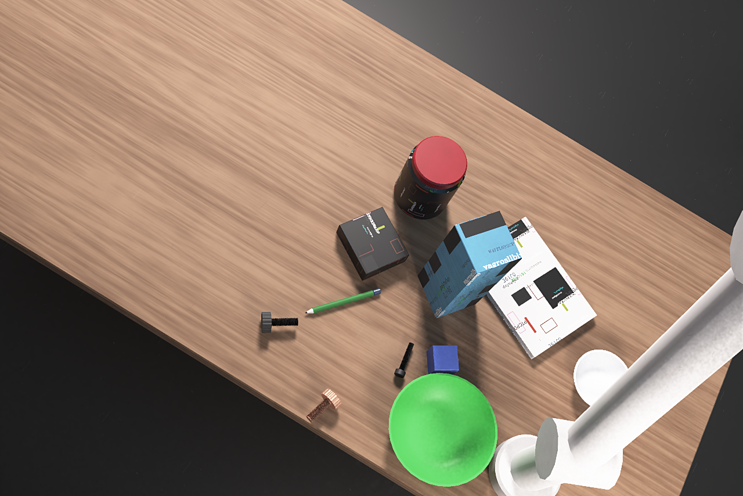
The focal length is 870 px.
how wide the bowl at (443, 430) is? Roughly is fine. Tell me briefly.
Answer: Approximately 6 inches.
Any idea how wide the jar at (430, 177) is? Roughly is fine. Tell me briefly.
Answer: It's about 3 inches across.
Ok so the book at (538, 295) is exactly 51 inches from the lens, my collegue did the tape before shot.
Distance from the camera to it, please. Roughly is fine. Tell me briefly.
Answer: The depth is 51 inches.
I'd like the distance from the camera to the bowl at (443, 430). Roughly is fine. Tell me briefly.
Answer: The depth is 47 inches.
